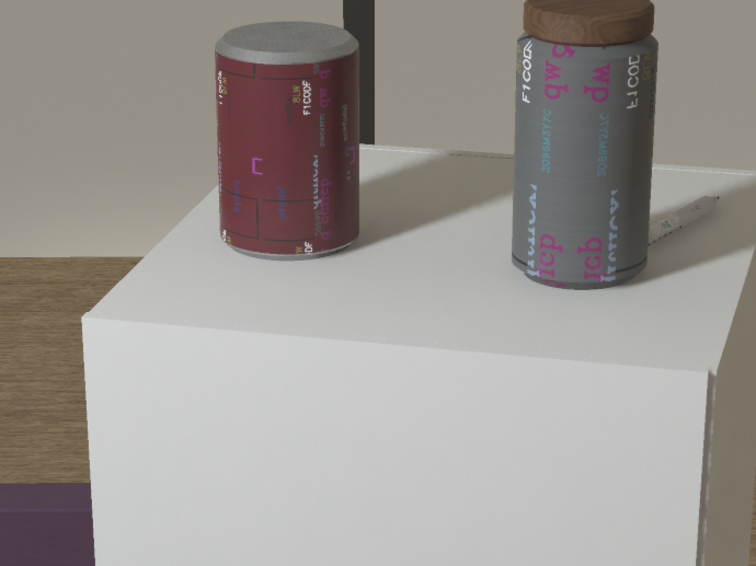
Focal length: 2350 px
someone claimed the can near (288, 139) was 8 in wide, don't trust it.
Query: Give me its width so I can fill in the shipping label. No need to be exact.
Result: About 3 in.
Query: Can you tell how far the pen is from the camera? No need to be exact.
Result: About 49 in.
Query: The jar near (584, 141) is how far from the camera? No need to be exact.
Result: About 45 in.
